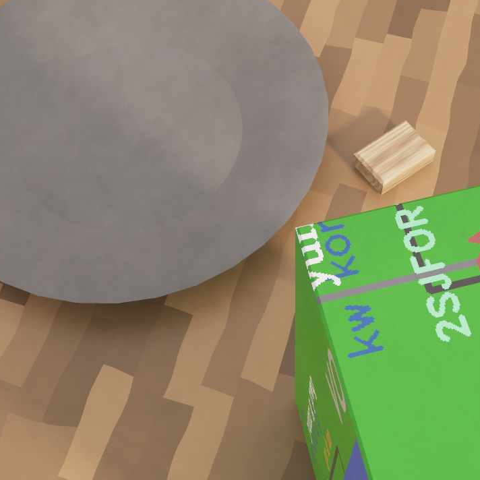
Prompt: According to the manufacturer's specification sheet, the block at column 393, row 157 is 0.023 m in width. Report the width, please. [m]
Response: 0.023 m

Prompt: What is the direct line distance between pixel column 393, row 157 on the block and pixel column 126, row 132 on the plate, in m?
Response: 0.13 m

